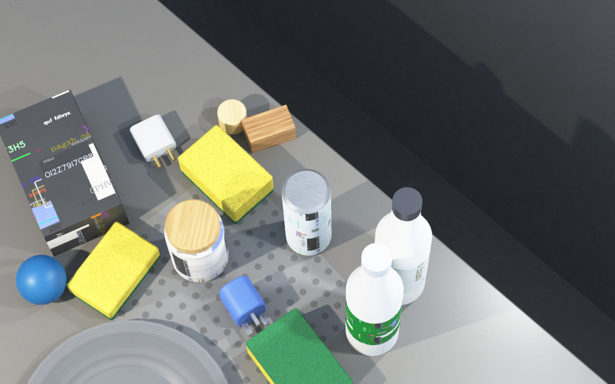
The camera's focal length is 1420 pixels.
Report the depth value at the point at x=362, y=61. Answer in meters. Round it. 2.3 meters, roughly.
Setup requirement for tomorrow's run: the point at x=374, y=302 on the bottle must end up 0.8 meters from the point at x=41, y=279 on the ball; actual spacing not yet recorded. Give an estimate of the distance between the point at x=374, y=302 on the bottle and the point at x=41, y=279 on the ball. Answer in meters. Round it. Around 0.4 meters, point to point.
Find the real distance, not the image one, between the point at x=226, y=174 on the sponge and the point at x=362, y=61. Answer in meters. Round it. Estimated: 0.7 meters.
